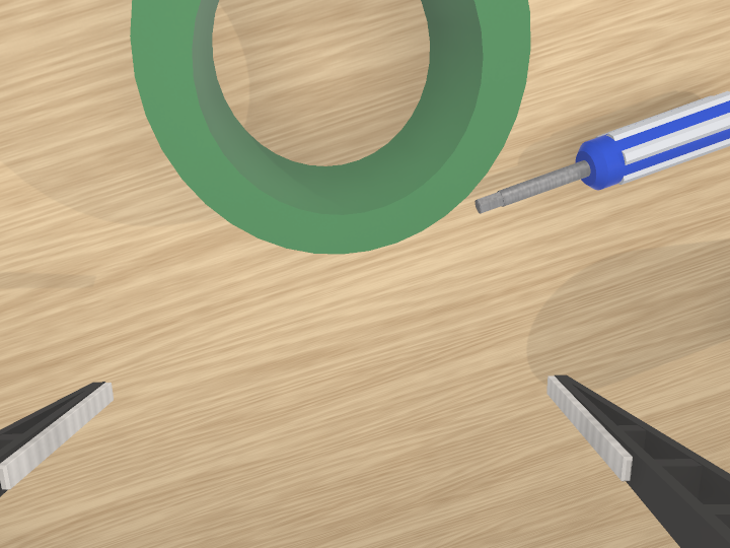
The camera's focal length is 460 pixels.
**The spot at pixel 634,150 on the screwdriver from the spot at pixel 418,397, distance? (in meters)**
0.16

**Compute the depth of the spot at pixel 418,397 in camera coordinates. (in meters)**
0.257

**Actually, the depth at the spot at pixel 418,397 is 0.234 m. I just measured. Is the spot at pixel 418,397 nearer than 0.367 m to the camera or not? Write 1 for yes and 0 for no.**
1

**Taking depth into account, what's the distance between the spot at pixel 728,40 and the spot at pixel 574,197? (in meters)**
0.074

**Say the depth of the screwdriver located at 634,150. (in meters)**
0.161

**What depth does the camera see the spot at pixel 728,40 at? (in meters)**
0.167

